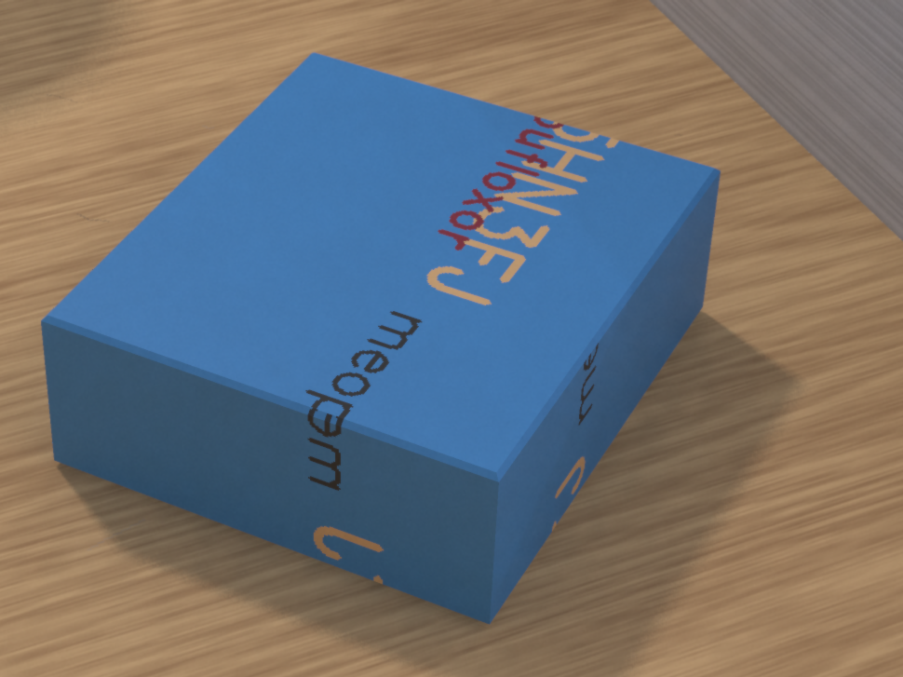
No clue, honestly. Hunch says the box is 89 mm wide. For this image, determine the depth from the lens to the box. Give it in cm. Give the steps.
Physical span ~ 8.2 cm
Opposite edges: (141, 222), (634, 408)
Span in the image = sqrt((634 - 141)**2 + (408 - 222)**2) = 527 px
Focal length ~ 2370 px
Distance from the camera = focal length * physical span / span in the image = 2370 * 8.2 / 527 = 36.9 cm
